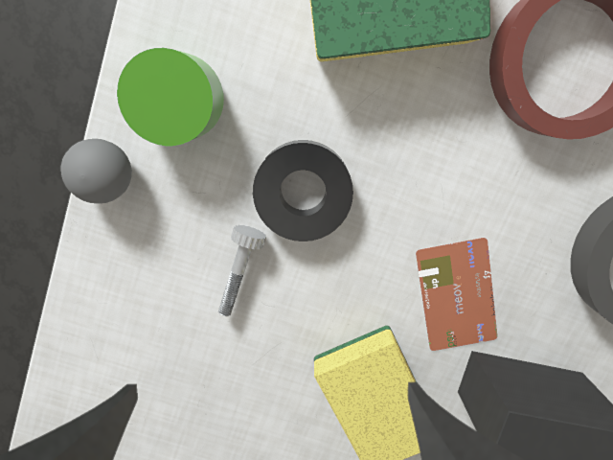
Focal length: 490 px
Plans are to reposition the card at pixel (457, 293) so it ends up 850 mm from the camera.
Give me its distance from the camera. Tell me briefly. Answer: Estimated at 373 mm.
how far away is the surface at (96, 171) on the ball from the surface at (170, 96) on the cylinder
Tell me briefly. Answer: About 66 mm apart.
